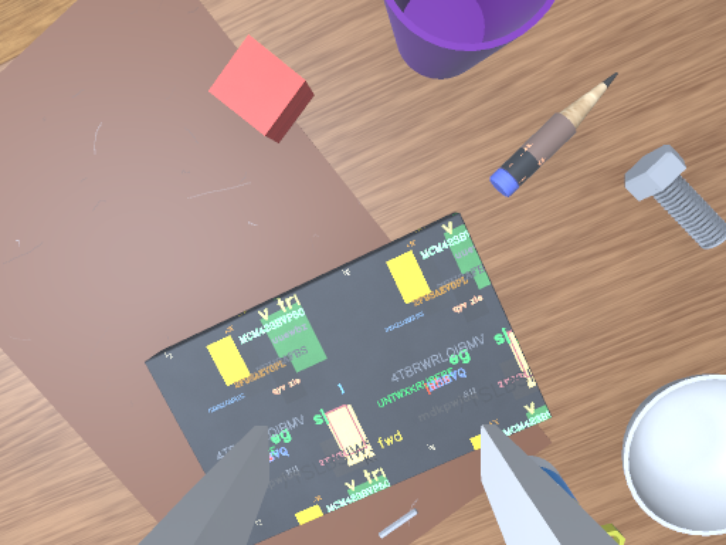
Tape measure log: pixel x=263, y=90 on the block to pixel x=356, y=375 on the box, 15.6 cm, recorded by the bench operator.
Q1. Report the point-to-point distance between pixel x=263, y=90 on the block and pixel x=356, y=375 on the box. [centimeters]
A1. 15.6

